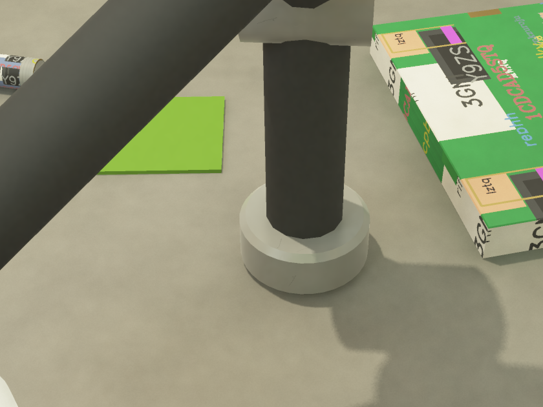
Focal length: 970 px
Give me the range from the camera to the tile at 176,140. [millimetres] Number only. 721
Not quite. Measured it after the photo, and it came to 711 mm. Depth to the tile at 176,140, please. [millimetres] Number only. 711
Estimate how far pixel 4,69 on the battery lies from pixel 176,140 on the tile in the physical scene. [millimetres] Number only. 152
